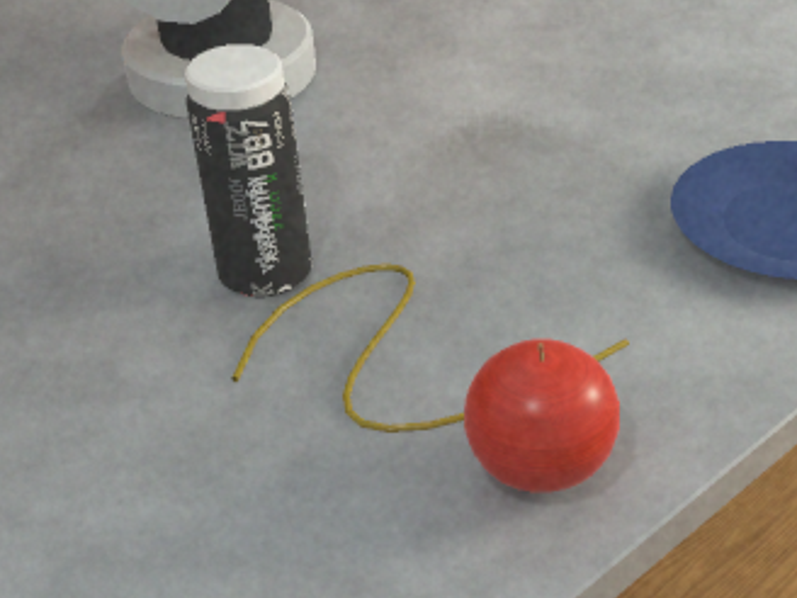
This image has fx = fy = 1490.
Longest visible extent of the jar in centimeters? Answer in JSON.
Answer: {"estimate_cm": 15.4}
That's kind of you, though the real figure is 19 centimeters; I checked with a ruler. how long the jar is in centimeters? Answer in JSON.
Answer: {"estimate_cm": 19}
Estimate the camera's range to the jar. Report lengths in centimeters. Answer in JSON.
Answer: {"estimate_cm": 107.8}
